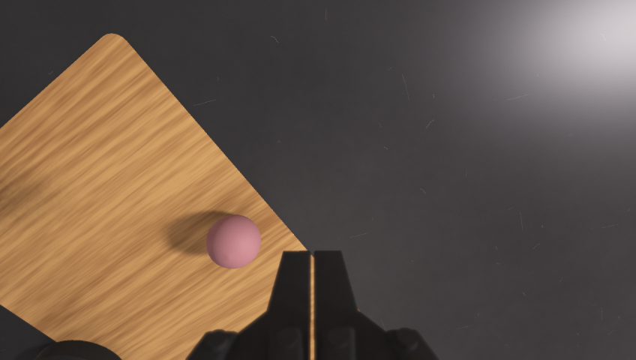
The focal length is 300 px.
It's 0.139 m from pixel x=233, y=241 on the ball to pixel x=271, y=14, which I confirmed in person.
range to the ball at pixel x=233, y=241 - 0.192 m
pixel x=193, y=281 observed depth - 0.243 m
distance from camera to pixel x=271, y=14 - 0.176 m
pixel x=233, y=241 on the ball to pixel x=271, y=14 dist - 0.139 m
